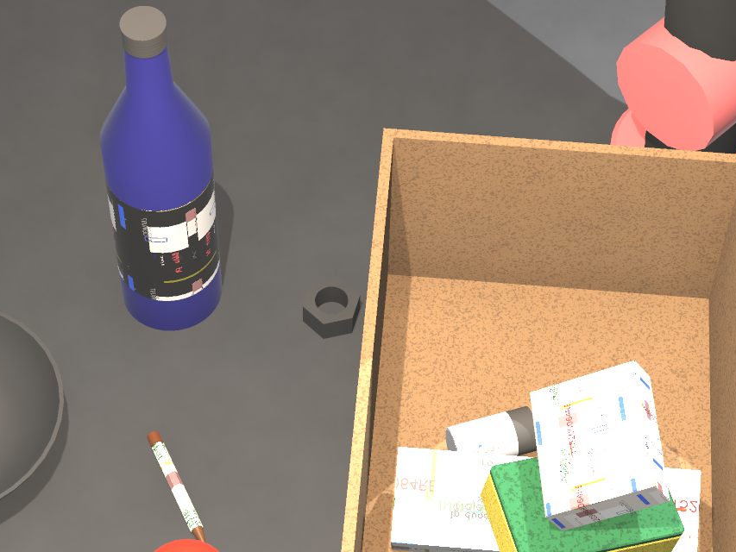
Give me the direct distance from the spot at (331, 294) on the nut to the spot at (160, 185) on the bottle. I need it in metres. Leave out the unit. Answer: 0.21
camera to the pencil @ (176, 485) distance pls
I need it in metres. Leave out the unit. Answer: 1.46
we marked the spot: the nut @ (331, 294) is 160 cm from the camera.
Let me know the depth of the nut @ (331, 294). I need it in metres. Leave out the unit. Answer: 1.6
